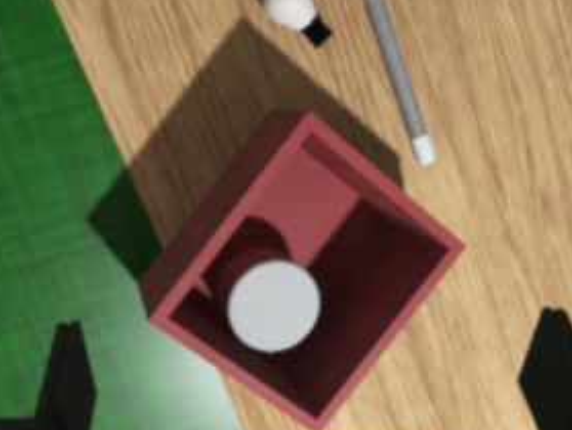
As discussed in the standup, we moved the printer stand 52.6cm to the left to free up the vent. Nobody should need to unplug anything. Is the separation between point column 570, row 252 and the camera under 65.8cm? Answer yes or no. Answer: yes
